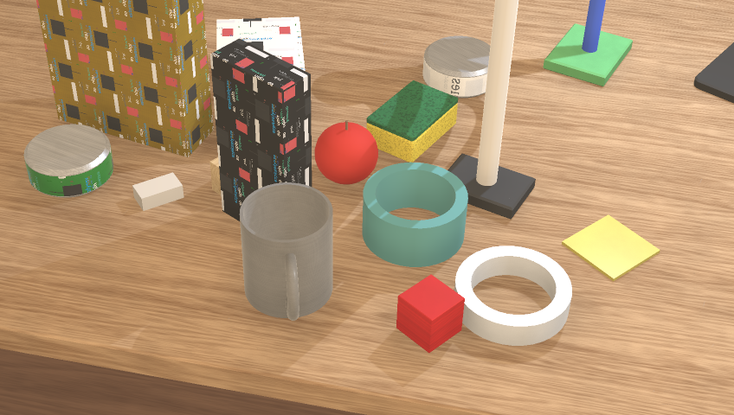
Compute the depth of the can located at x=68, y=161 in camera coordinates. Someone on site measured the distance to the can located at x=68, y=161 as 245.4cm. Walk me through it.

Distance: about 245.4 cm (as stated)
Answer: 245.4 cm
